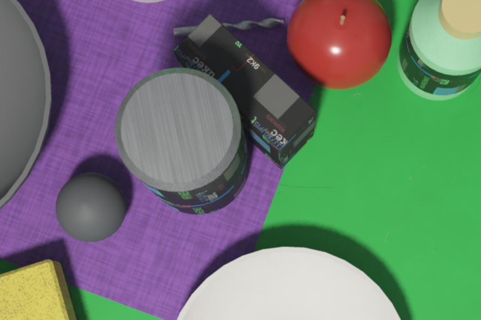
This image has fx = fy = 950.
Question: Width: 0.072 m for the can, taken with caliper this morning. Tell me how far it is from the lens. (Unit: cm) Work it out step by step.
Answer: True span = 7.2 cm (as stated)
Edges: (145, 185), (229, 93)
Span in pixels = √((229 − 145)² + (185 − 93)²) = 125 px
Depth = focal length × true span / span in pixels = 950 × 7.2 / 125 = 54.7 cm
